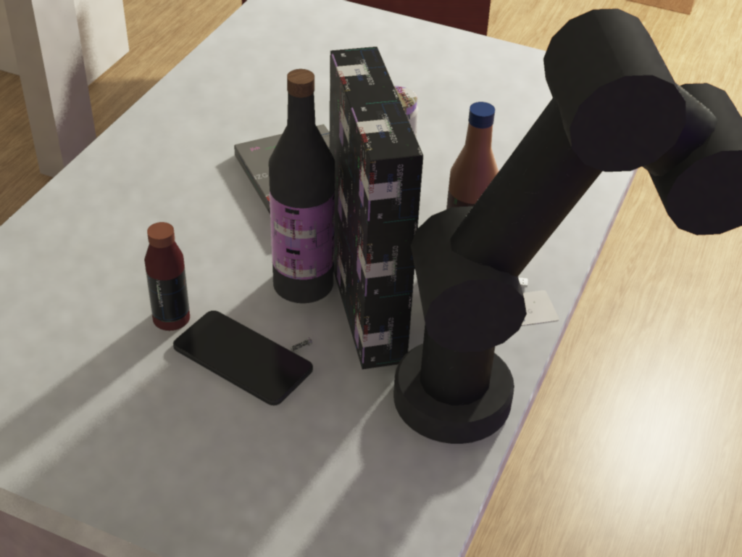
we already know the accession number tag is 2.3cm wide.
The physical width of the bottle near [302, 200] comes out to 7cm.
